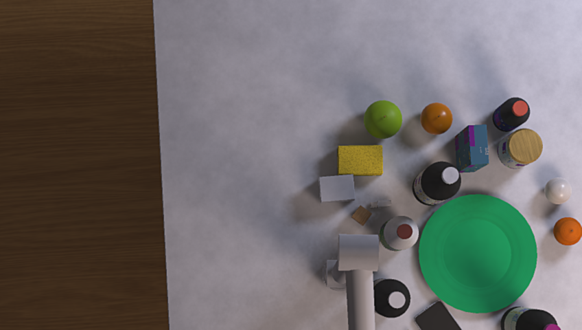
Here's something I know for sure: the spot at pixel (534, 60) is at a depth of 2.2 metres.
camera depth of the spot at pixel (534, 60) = 2.2 metres
